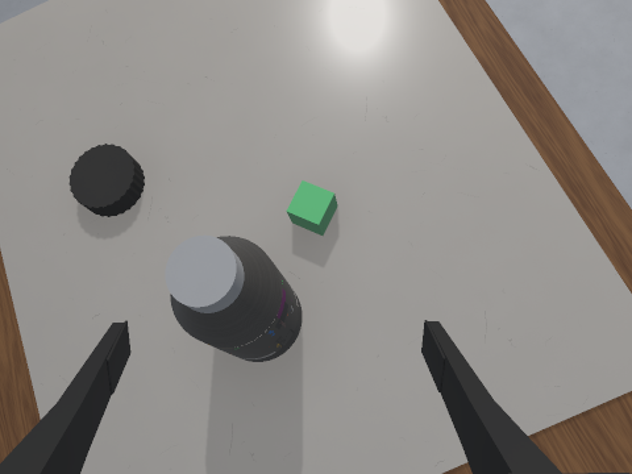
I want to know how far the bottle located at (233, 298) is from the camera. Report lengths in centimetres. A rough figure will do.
23 centimetres

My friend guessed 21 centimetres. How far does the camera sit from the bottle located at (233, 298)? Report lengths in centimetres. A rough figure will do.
23 centimetres

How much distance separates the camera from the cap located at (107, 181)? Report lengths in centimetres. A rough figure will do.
35 centimetres

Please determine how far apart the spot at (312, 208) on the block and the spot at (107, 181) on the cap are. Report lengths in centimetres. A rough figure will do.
13 centimetres

